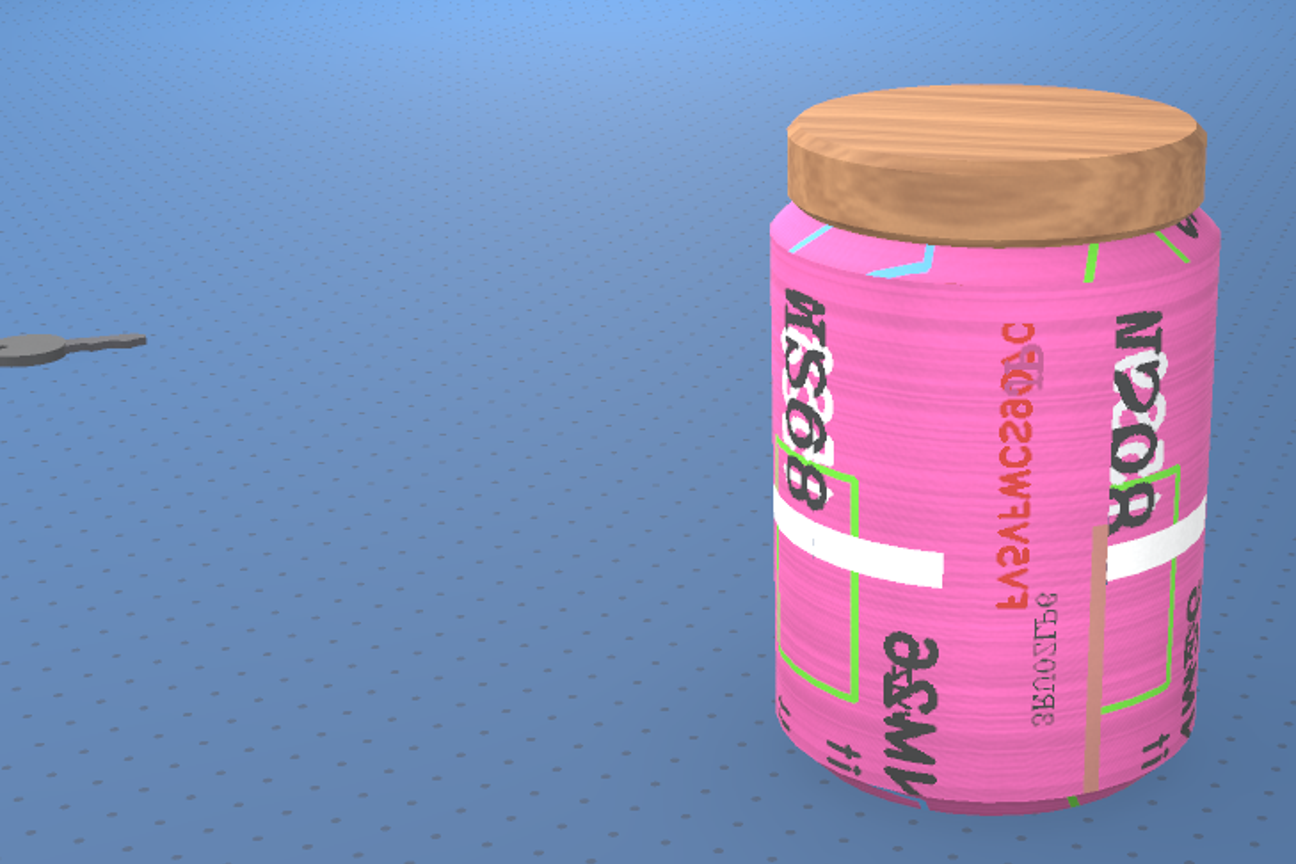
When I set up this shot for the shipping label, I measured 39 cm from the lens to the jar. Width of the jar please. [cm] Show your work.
Distance from the camera ≈ 39.0 cm (as stated)
Edges: (774, 449), (1208, 449)
Apparent span = 1208 − 774 = 434 px
Focal length ≈ 2260 px
Physical span = distance from the camera × apparent span / focal length = 39.0 × 434 / 2260 = 7.5 cm
